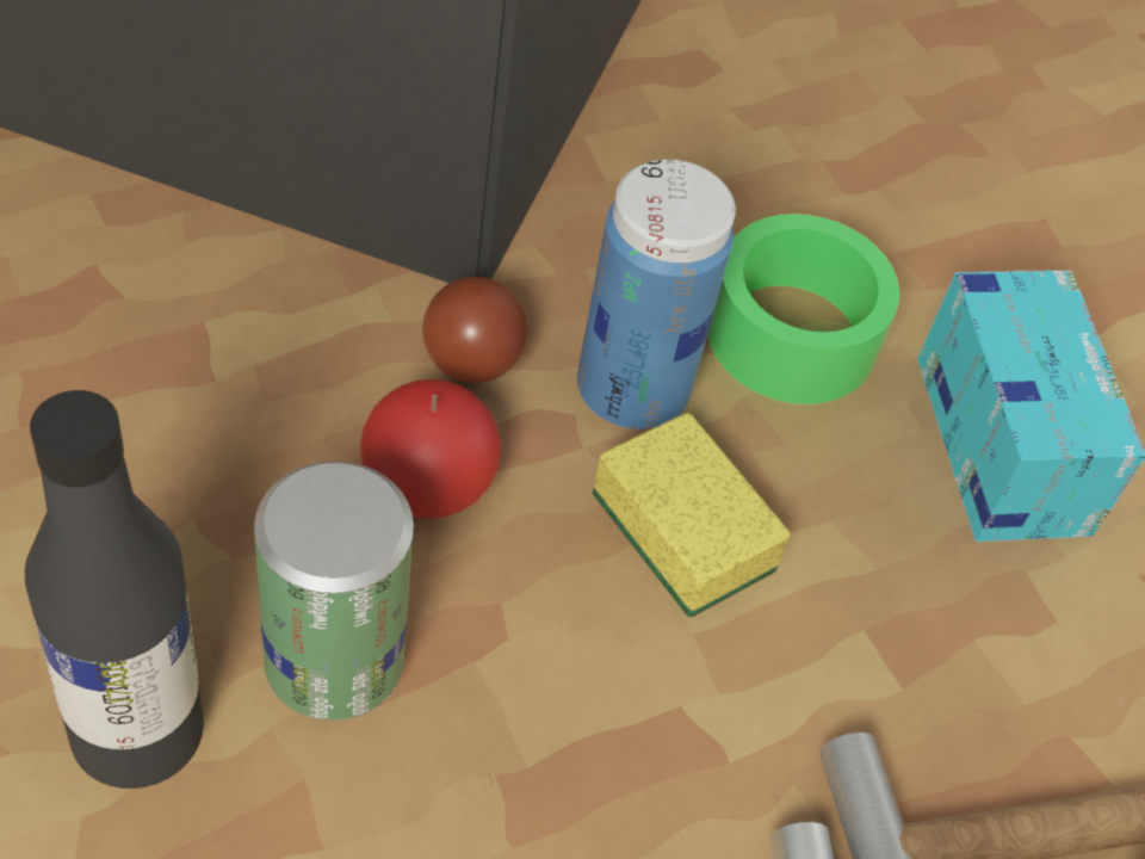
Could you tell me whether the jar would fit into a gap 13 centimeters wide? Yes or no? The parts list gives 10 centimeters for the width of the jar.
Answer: Yes.
